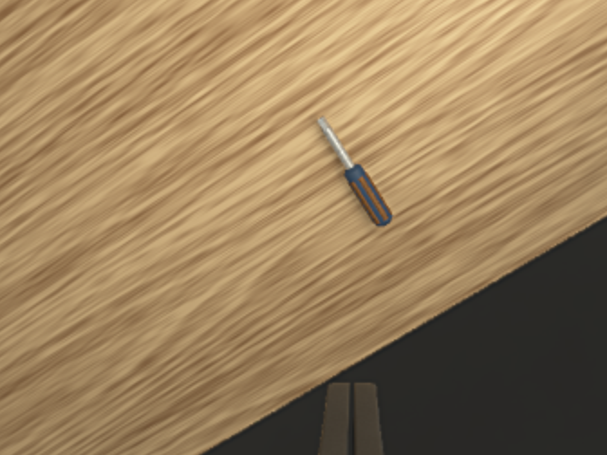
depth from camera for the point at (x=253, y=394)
49.7 centimeters

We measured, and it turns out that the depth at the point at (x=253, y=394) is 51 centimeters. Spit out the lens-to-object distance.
51 centimeters

